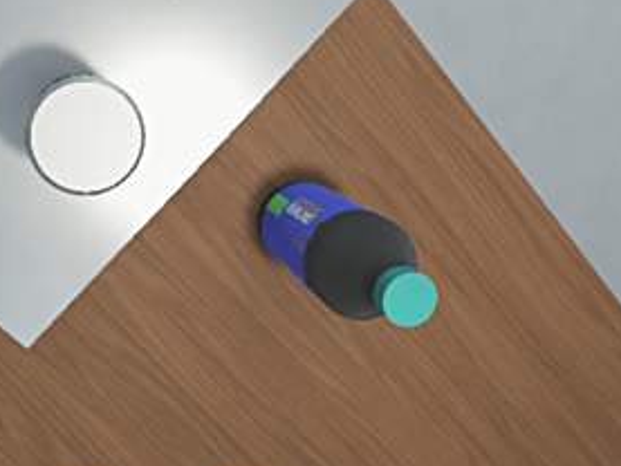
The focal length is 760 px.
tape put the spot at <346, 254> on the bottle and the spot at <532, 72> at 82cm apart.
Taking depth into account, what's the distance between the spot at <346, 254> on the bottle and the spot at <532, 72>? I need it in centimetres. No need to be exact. 82cm
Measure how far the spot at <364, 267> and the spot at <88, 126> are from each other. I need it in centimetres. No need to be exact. 13cm
